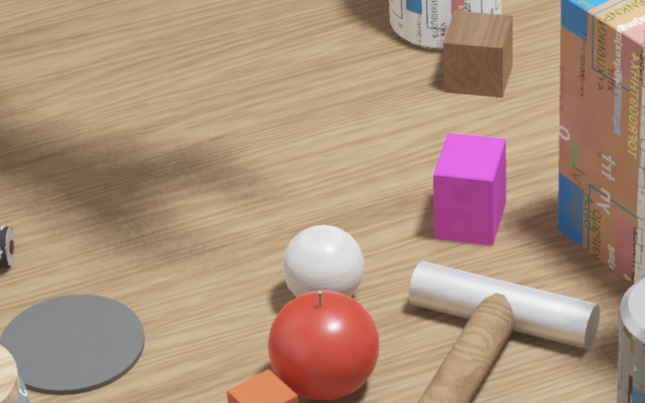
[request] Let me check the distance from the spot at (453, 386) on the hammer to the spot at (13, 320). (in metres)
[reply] It's about 0.28 m.
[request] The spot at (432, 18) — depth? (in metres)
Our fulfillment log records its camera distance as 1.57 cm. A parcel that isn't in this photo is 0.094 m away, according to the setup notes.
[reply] I think there's been a mix-up: it looks like 1.57 m, not 1.57 cm.
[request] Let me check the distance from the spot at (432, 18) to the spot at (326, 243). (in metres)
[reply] They're about 0.28 m apart.
